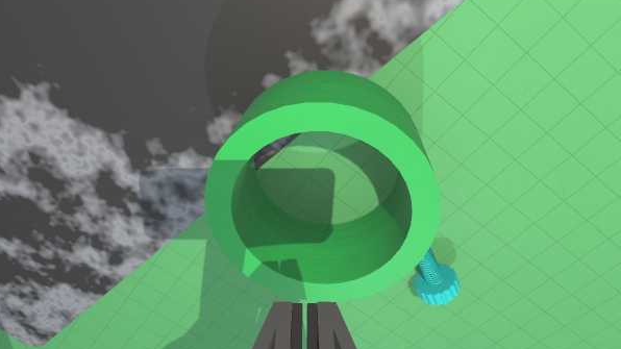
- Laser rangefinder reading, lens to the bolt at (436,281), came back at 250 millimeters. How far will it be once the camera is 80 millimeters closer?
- 170 millimeters
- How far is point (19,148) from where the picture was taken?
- 249 millimeters
